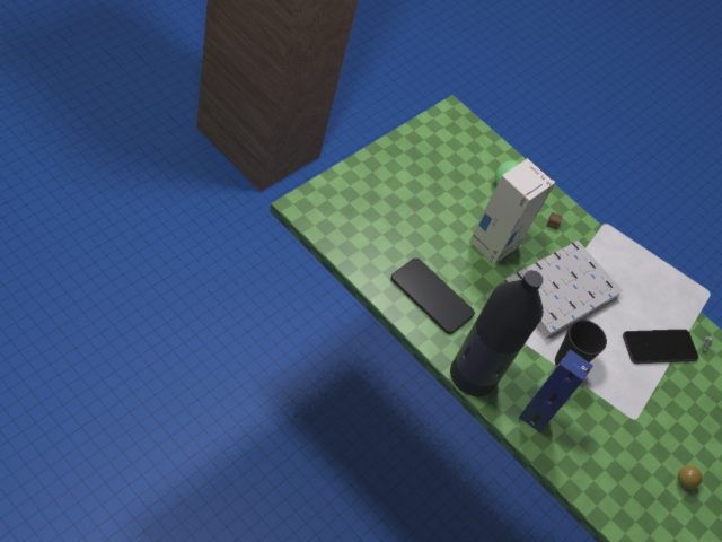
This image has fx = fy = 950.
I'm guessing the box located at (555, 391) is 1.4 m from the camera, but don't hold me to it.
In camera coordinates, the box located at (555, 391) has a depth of 1.55 m.
